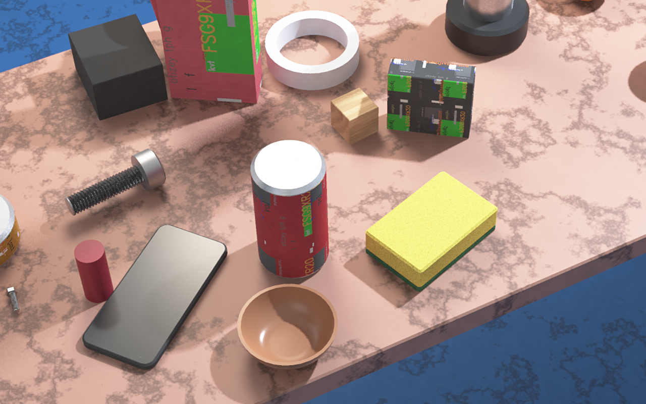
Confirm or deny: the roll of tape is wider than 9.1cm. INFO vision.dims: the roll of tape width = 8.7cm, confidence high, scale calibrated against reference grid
no
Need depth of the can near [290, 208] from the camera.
It's 101.4cm away.
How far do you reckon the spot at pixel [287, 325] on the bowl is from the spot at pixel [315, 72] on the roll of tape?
I get 27.5cm.
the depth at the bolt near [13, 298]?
The camera is 106.9cm from the bolt near [13, 298].
